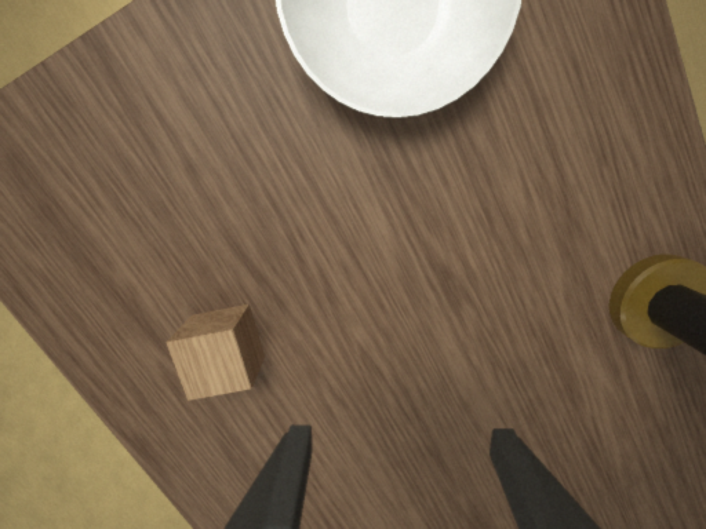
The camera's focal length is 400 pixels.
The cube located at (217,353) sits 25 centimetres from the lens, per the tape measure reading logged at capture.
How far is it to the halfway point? 12.5 centimetres
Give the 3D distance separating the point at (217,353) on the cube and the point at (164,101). 16 centimetres
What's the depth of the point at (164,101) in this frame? 24.9 centimetres
